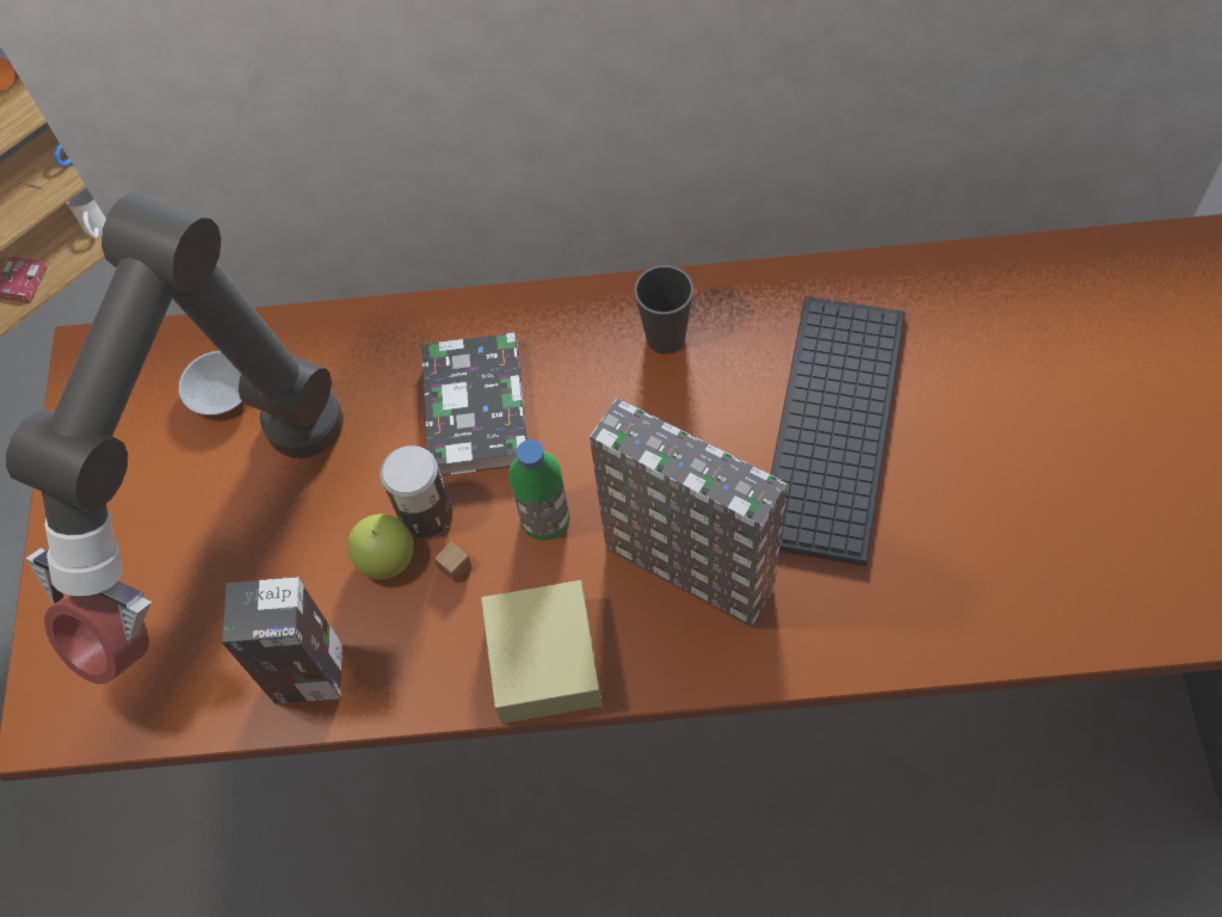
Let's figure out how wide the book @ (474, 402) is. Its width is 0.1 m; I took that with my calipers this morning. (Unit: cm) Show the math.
Actual size = 10.0 cm (given)
So the width is 10.0 cm.
